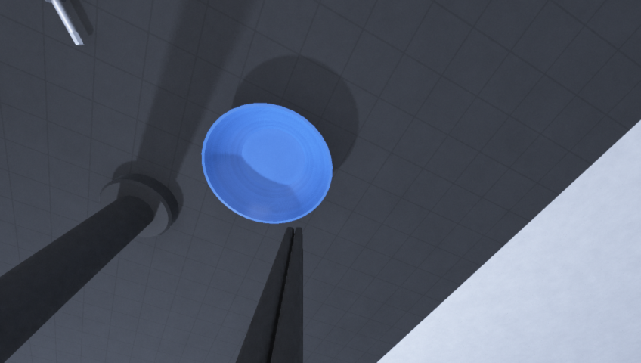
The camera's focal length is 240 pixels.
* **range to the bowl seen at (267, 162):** 29.1 cm
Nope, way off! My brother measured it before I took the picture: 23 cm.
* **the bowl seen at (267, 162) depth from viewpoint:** 23 cm
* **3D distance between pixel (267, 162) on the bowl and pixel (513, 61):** 22.5 cm
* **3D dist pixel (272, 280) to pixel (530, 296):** 172.6 cm
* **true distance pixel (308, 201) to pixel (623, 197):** 145.1 cm
